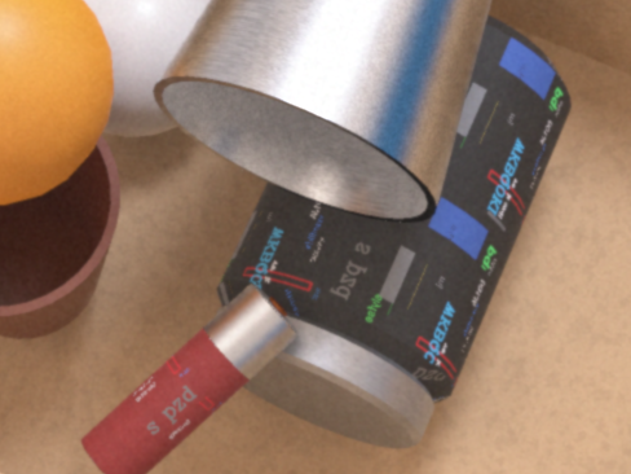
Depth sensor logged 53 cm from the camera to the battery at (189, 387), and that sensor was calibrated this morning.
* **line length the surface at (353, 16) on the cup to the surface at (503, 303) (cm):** 17.8
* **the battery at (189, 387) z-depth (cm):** 53
